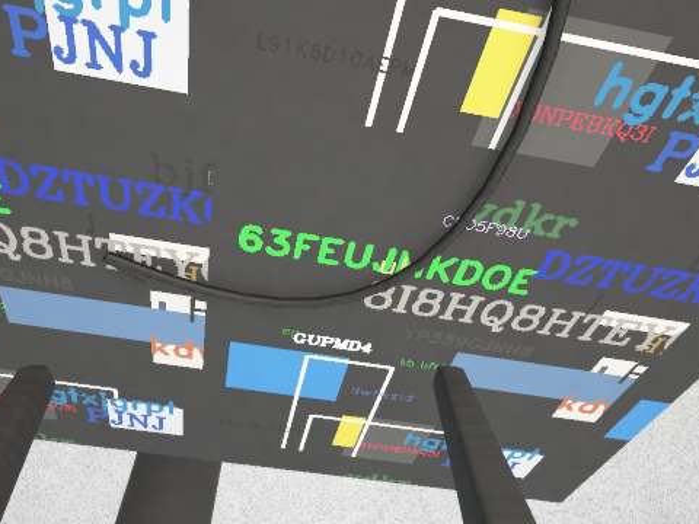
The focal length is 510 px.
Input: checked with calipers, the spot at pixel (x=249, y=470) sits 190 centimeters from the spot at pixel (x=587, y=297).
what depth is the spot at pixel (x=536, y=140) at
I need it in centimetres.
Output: 19 centimeters
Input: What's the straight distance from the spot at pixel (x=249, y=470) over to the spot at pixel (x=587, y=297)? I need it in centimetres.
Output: 190 centimeters
